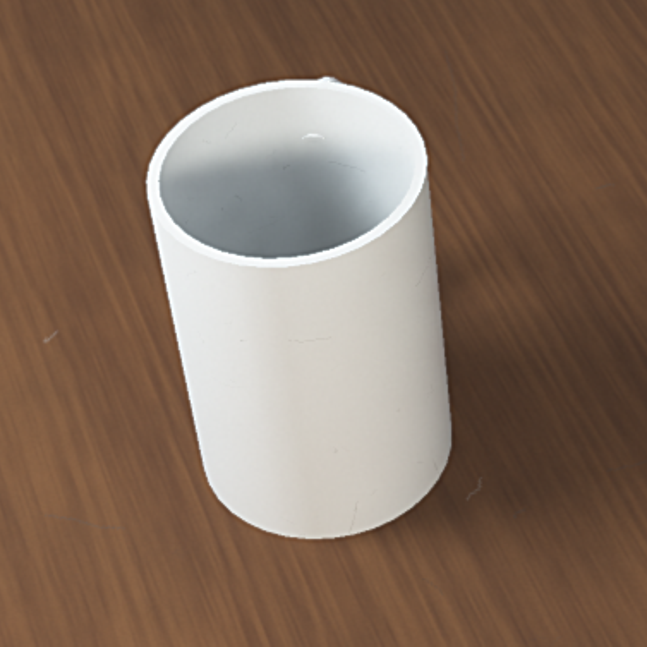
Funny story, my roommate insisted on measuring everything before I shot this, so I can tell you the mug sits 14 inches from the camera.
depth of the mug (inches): 14
